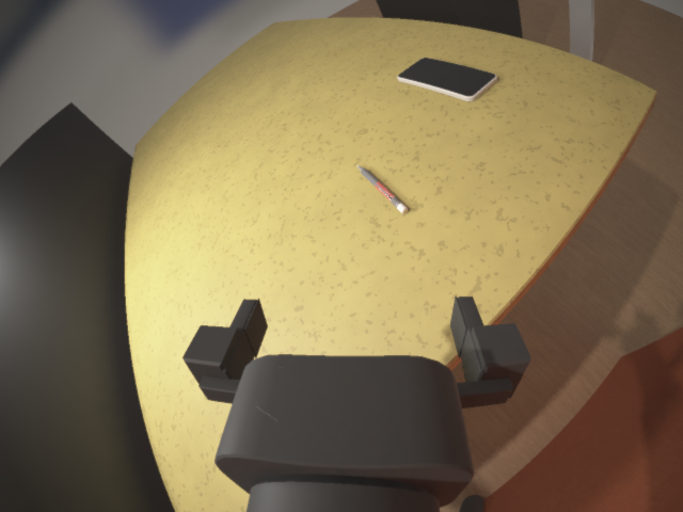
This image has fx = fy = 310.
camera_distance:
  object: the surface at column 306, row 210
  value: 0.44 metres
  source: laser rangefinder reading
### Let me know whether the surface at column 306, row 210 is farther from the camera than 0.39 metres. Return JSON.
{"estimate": true}

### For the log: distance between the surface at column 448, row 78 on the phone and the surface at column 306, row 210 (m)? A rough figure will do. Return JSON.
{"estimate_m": 0.33}

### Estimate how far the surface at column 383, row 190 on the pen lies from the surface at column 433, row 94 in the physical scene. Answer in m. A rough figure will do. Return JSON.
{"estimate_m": 0.22}

